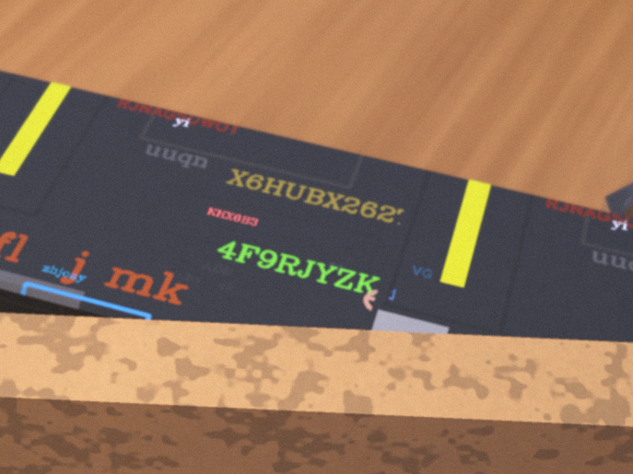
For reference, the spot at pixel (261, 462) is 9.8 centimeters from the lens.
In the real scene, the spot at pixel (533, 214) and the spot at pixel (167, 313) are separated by 4.4 centimeters, point to point.
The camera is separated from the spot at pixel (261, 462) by 9.8 centimeters.
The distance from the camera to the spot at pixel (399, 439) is 9.6 centimeters.
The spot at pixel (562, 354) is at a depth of 9.8 centimeters.
